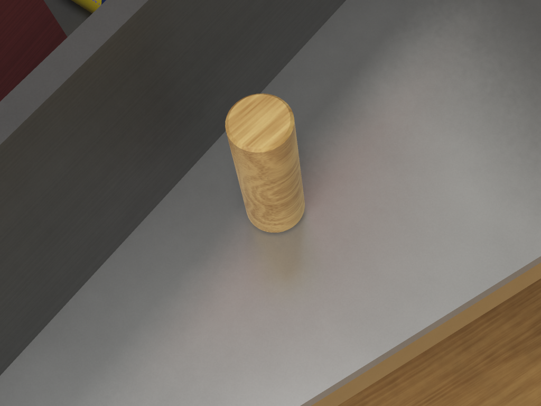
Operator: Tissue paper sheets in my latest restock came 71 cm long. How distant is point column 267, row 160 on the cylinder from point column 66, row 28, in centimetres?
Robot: about 18.2 cm
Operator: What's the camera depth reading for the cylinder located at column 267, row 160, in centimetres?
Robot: about 36.4 cm
